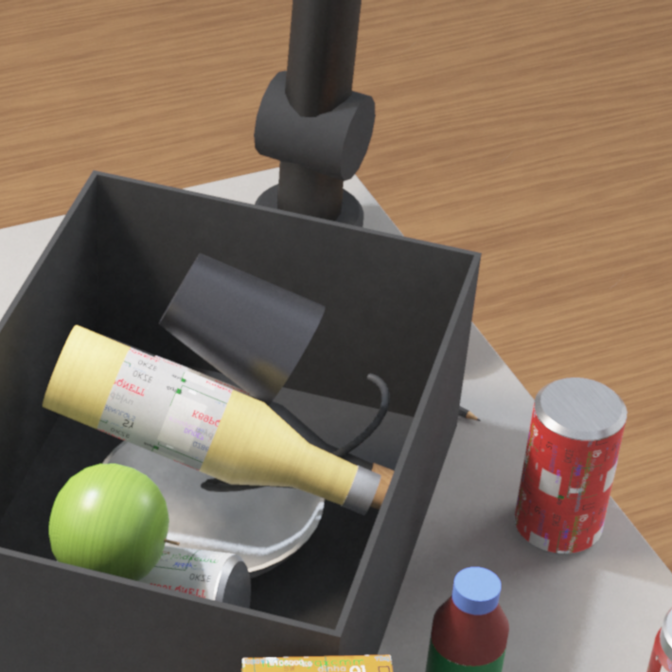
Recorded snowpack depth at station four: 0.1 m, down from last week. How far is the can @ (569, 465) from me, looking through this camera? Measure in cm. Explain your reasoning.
Physical span ≈ 13.2 cm
Opposite edges: (551, 551), (586, 379)
Span in the image = √((586 - 551)² + (551 - 379)²) = 176 px
Focal length ≈ 2160 px
Distance from the camera = focal length · physical span / span in the image = 2160 · 13.2 / 176 = 162.0 cm
